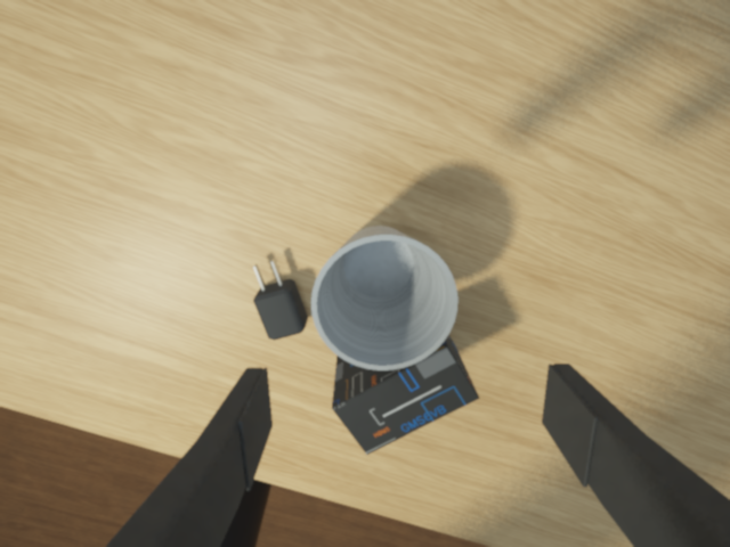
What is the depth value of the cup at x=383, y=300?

29.6 centimeters

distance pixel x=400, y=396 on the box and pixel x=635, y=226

20.4 centimeters

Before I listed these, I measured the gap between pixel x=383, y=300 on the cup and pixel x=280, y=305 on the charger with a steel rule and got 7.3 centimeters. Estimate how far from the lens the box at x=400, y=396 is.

25 centimeters

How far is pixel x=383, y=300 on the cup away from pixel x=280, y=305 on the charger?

7.3 centimeters

